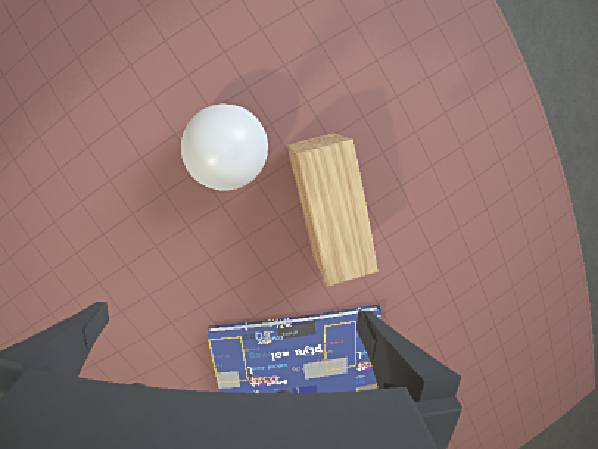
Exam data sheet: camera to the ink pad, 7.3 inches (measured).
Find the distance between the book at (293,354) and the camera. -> Roughly 12.8 inches from the viewpoint.
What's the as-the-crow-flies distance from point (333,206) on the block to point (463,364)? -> 9.9 inches
